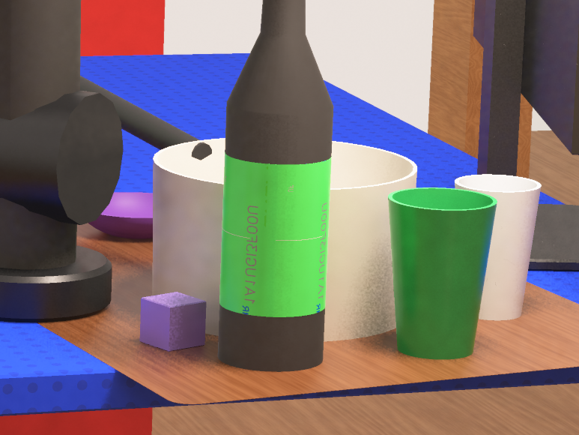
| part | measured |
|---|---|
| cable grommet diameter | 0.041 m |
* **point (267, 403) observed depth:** 5.36 m
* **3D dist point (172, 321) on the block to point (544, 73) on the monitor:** 0.42 m
